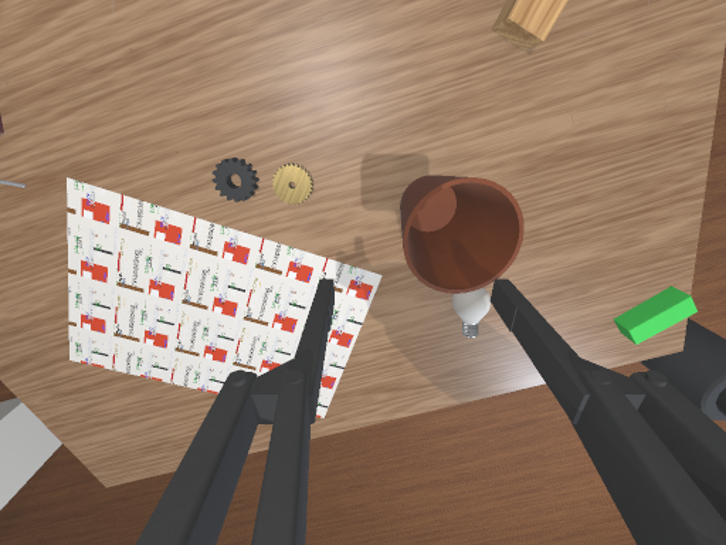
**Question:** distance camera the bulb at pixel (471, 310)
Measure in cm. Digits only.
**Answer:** 31

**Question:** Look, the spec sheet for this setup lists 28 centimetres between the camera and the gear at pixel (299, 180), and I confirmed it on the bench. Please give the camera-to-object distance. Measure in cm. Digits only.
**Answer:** 28

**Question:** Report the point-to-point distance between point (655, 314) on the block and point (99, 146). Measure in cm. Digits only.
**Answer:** 55

